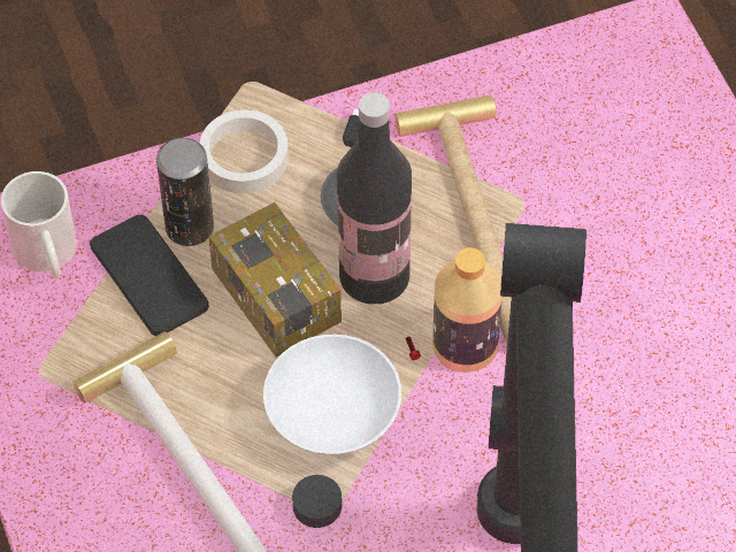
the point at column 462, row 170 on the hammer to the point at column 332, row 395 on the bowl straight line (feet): 1
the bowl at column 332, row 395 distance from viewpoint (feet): 8
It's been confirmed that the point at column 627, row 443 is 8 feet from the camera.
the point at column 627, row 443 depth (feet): 8
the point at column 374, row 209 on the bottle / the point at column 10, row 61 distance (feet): 5
